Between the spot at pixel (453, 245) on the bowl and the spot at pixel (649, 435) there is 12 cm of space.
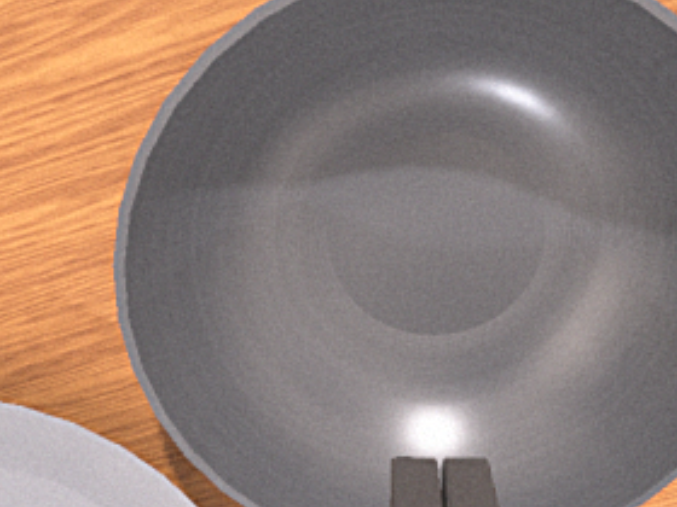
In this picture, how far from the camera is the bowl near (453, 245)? 32.9 cm
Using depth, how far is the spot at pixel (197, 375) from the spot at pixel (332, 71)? 13.9 cm
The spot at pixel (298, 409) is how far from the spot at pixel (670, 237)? 18.4 cm
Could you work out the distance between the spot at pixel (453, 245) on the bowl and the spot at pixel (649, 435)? 12 cm
